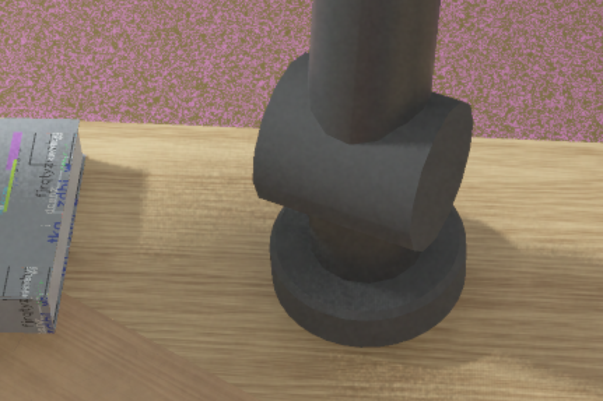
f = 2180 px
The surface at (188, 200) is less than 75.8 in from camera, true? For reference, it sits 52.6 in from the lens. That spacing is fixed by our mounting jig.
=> yep
